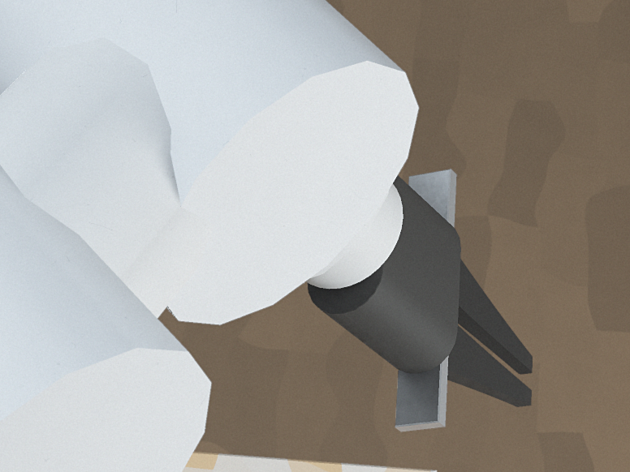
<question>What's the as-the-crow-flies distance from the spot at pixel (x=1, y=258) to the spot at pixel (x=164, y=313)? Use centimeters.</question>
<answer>About 164.8 centimetres, straight-line.</answer>
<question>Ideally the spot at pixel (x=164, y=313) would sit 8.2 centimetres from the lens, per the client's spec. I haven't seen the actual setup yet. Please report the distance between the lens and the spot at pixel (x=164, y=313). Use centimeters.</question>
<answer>Close to 219.4 centimetres.</answer>
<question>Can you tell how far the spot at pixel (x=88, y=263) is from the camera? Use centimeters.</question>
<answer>I'd say 56.6 centimetres.</answer>
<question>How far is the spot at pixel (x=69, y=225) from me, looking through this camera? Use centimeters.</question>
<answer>Roughly 58 centimetres.</answer>
